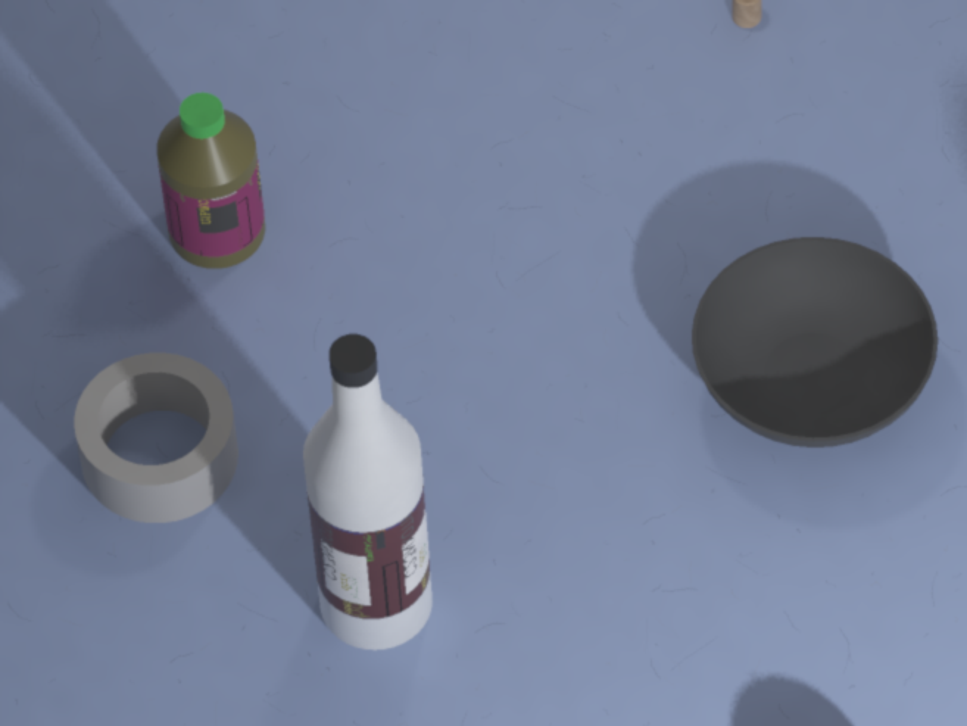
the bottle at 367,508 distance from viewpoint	3.24 m.
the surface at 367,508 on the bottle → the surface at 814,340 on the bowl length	0.42 m.
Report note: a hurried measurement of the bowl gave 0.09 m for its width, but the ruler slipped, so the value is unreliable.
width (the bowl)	0.17 m.
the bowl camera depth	3.52 m.
